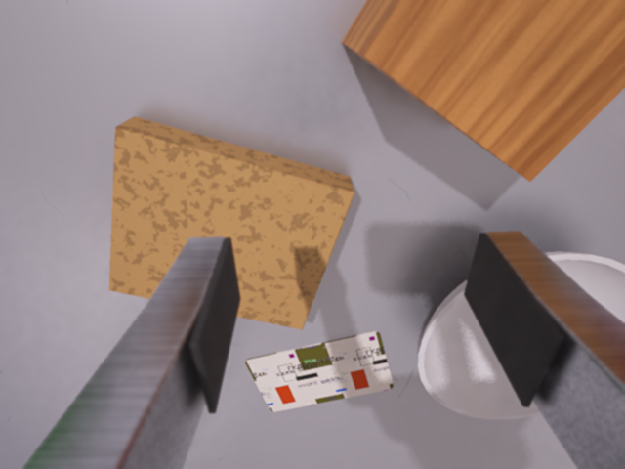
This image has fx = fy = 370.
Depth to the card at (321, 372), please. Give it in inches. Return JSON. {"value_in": 9.4}
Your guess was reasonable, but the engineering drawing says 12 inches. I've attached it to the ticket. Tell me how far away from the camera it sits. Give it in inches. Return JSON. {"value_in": 12}
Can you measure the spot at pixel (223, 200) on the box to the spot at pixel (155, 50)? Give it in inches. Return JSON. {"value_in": 3.2}
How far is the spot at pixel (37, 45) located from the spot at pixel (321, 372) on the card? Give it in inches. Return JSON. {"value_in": 10.9}
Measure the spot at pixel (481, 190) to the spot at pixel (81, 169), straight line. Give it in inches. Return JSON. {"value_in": 9.3}
